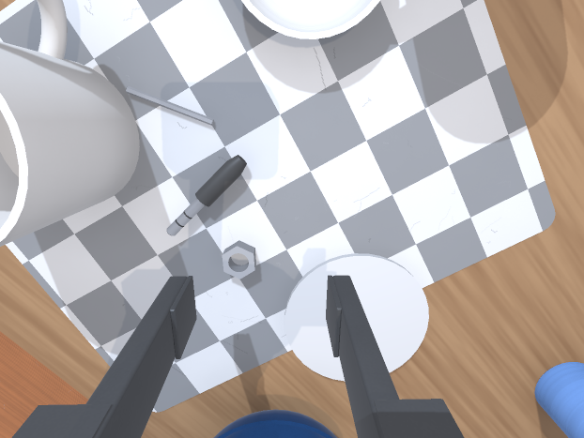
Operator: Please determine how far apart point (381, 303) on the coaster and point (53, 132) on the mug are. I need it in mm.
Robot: 197 millimetres
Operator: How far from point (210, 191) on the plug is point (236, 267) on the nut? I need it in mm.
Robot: 52 millimetres
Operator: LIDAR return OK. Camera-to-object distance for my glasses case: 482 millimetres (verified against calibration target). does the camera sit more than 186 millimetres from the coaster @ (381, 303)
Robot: yes
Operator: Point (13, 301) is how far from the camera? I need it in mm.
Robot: 223 millimetres
